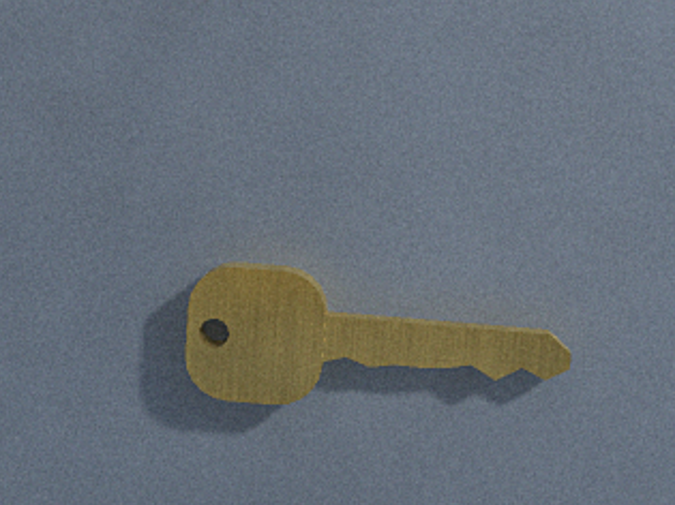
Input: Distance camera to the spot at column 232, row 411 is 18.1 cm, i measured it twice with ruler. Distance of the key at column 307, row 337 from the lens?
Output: about 17.4 cm
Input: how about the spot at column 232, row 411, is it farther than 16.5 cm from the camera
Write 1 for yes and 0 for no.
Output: 1
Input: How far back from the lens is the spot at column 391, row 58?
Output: about 16.9 cm
